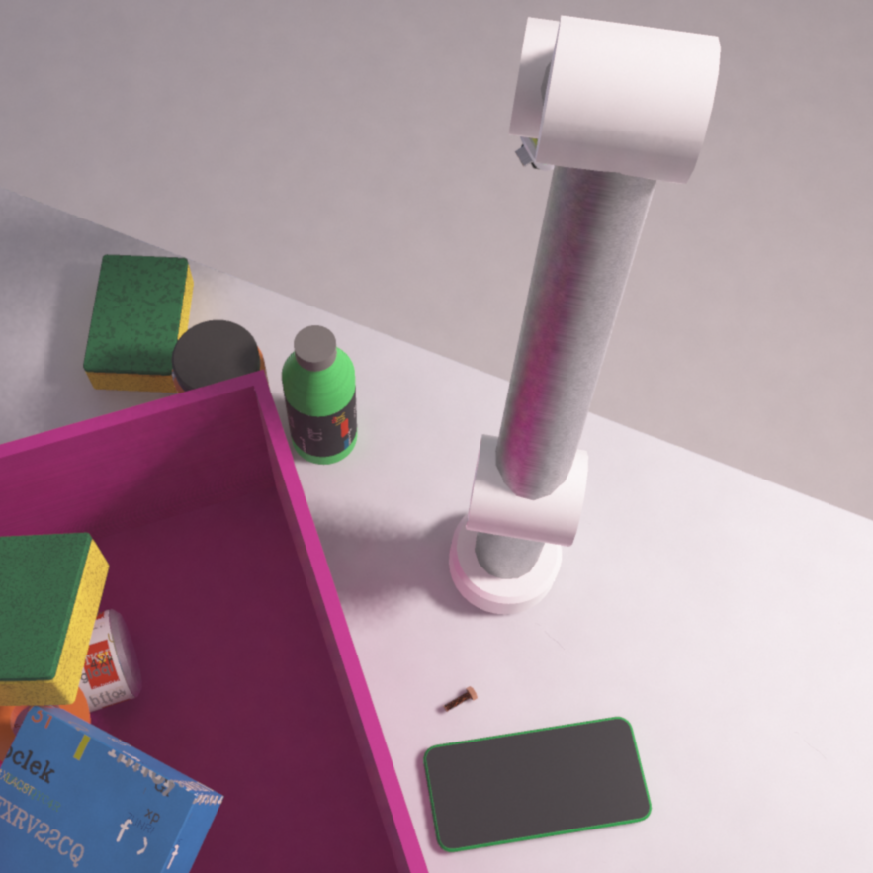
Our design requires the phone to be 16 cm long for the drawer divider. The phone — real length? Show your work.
Distance ~ 76.8 cm
Edges: (430, 801), (642, 766)
Apparent span = sqrt((642 - 430)**2 + (801 - 766)**2) = 215 px
Focal length ~ 1070 px
True span = distance * apparent span / focal length = 76.8 * 215 / 1070 = 15.4 cm
